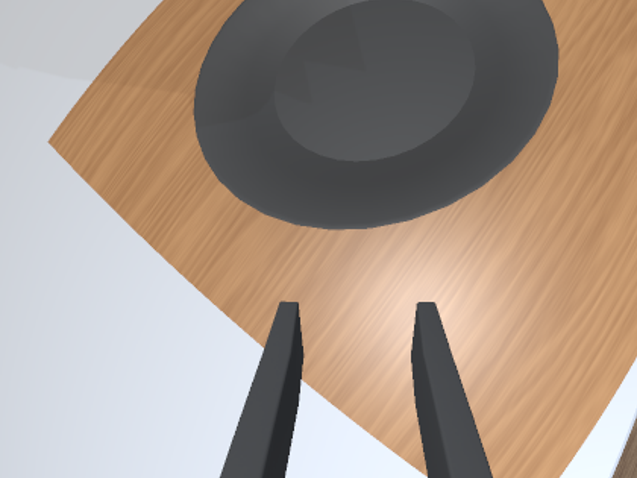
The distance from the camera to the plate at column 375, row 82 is 0.273m.
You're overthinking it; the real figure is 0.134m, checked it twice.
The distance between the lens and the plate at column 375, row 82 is 0.134m.
